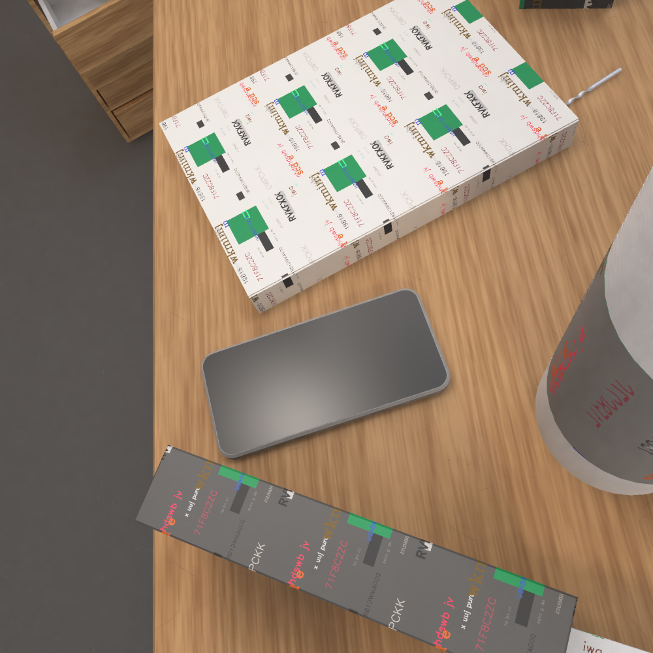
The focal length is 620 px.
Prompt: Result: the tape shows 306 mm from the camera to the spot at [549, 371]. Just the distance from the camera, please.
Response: It's 306 mm.

